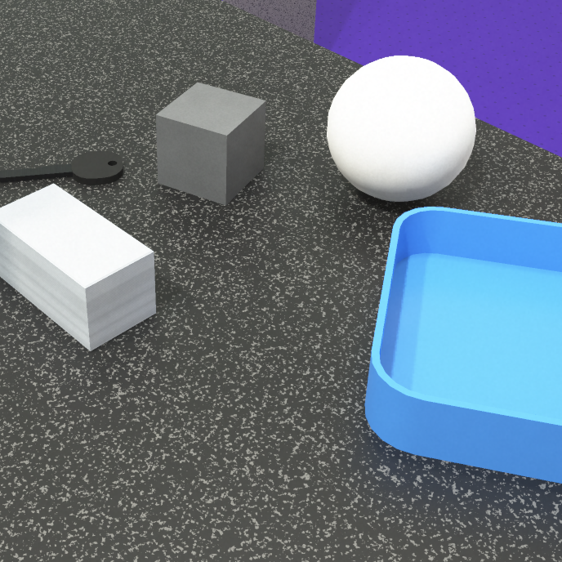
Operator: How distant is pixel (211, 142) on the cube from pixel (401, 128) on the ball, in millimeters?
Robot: 73
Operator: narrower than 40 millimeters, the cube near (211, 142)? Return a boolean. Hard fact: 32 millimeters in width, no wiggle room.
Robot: true
